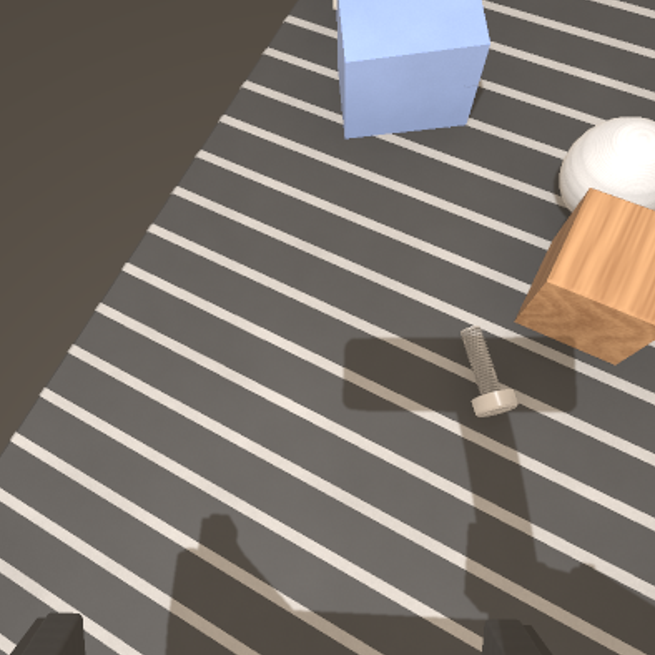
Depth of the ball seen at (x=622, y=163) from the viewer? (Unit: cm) 21.4 cm
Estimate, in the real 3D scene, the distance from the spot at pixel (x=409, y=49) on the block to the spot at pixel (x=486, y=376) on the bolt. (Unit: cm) 12.8 cm
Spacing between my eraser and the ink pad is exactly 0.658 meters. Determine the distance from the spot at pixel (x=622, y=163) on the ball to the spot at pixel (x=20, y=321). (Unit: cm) 104.1 cm
